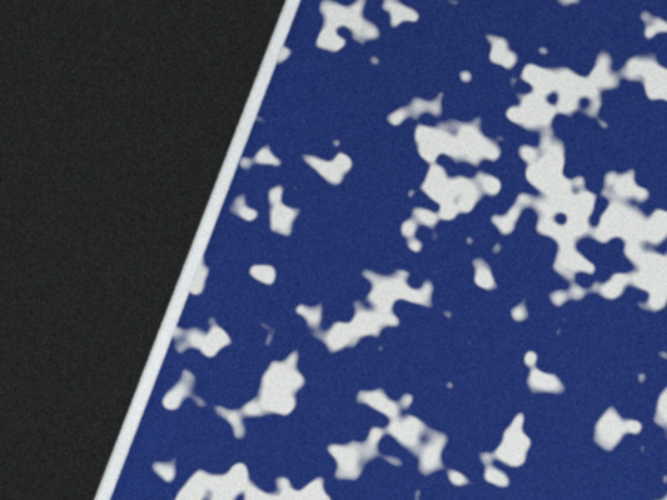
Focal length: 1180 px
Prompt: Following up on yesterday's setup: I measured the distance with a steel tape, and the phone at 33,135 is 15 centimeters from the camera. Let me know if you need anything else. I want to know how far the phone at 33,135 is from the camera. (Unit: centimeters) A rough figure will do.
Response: 15

